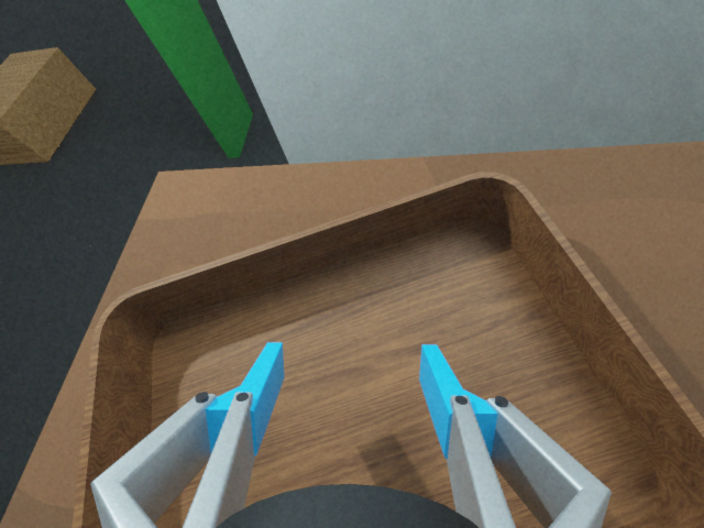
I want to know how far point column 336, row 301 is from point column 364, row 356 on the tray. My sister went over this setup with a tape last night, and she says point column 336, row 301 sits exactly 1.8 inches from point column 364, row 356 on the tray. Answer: 1.8 inches.
